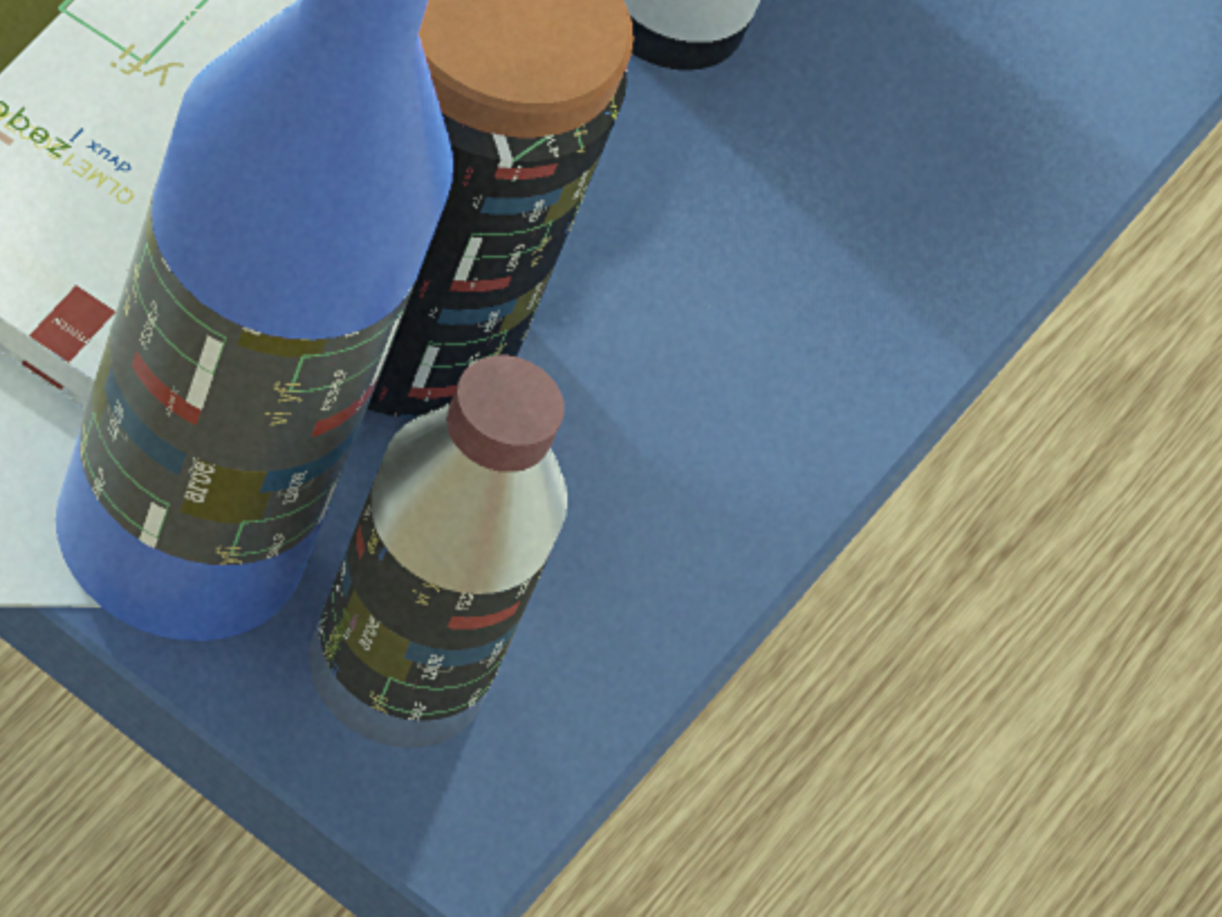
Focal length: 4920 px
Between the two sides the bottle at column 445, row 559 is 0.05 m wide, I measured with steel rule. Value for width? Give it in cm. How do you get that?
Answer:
True size ≈ 5.0 cm, as given
No estimate is needed, so the answer is 5.0 cm.
